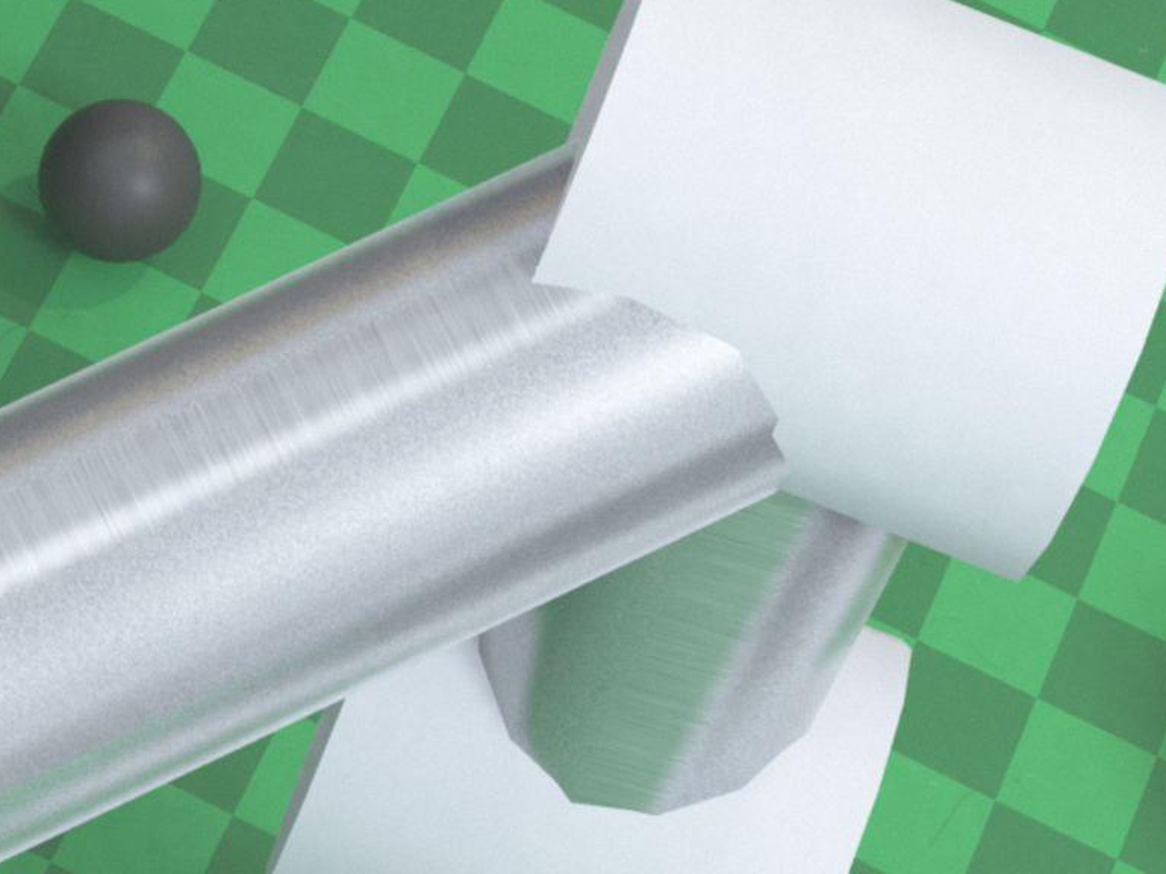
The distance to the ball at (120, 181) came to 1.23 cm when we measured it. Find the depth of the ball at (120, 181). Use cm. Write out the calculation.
1.23 cm can't be right, so I'll go by the picture.
Physical size ≈ 3.4 cm
Edge pixels: (38, 181), (200, 181)
Apparent size = 200 - 38 = 162 px
Focal length ≈ 5890 px
Distance = focal length * physical size / apparent size = 5890 * 3.4 / 162 = 123.6 cm
